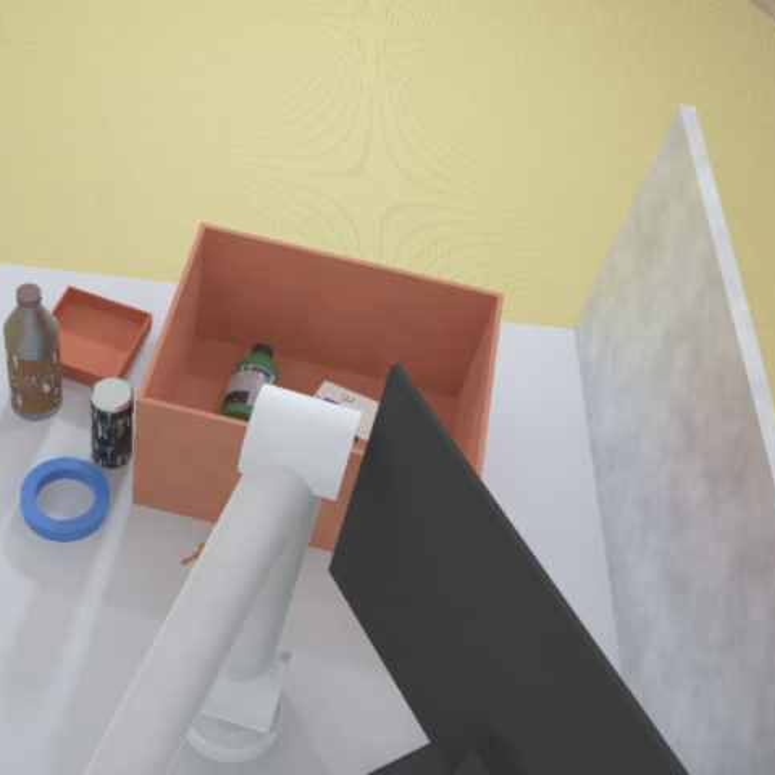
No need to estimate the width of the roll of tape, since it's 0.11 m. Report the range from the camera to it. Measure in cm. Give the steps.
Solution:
True size = 11.0 cm, as given
Edge pixels: (20, 499), (108, 499)
Size in pixels = 108 - 20 = 88 px
Focal length ≈ 1170 px
Distance = focal length × true size / size in pixels = 1170 × 11.0 / 88 = 146.2 cm
